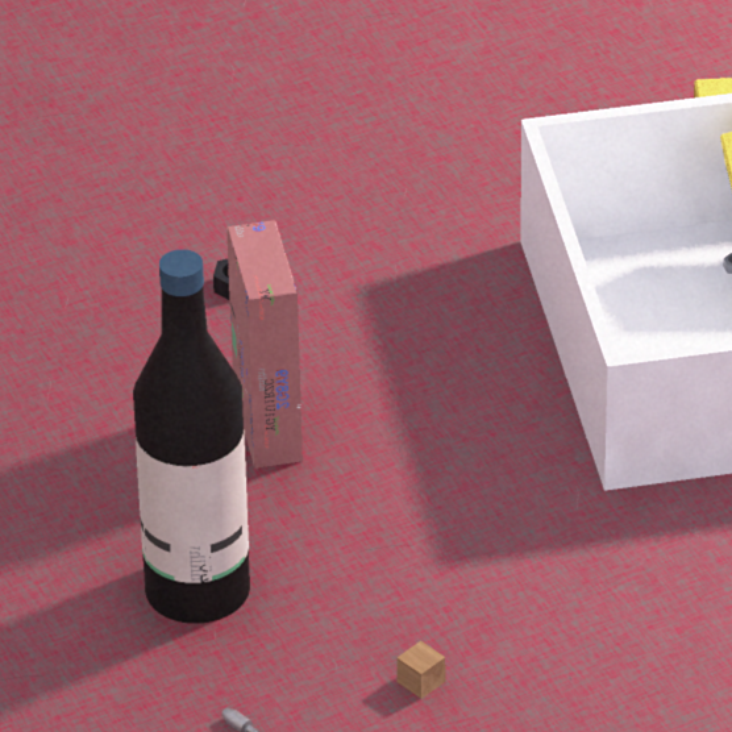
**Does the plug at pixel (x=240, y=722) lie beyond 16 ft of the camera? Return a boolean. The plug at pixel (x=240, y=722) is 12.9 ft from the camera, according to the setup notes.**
False

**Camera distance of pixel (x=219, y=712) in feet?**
The depth is 13 ft.

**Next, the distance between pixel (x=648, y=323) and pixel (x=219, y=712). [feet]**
Straight line: 2.1 ft.

